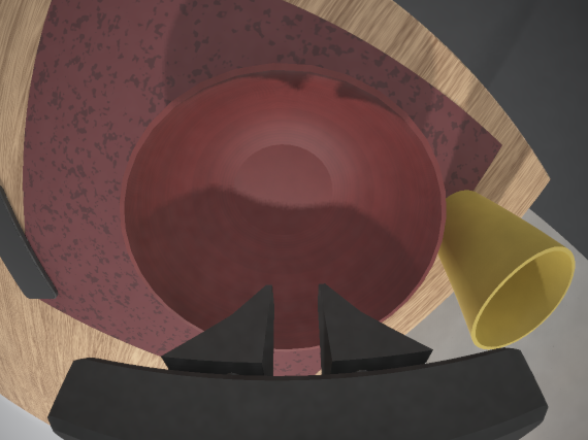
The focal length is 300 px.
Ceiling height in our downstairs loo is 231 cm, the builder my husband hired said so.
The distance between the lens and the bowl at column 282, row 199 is 22 cm.
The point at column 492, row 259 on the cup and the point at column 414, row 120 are 11 cm apart.
